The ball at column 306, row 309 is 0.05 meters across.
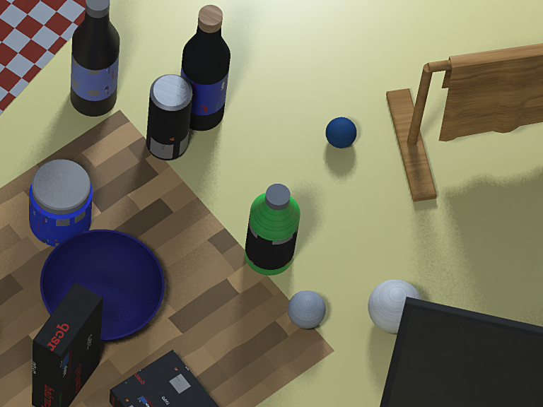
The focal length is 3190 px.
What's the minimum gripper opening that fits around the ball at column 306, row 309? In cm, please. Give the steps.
Physical span ~ 5.0 cm (given)
No estimate is needed, so the answer is 5.0 cm.
